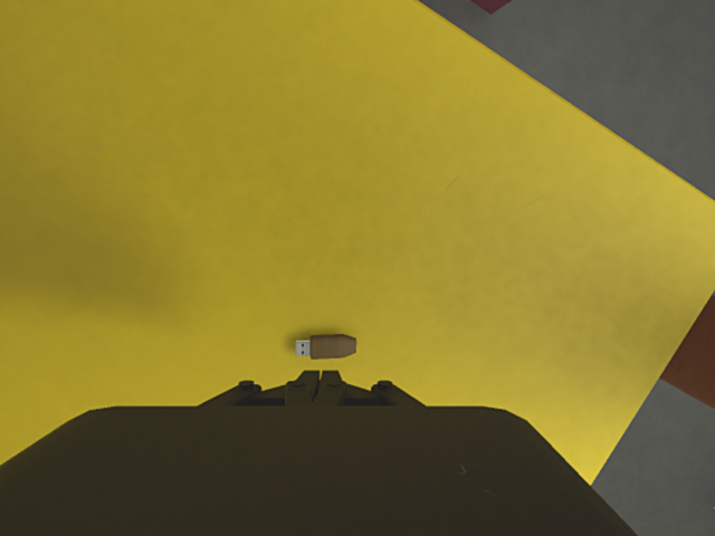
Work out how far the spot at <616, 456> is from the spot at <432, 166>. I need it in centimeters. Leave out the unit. 132
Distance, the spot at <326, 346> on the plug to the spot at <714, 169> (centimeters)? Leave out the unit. 122.6
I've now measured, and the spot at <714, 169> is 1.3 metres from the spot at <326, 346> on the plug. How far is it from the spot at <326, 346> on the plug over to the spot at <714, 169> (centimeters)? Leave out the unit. 130
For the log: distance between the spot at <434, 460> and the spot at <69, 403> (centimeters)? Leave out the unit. 20.5
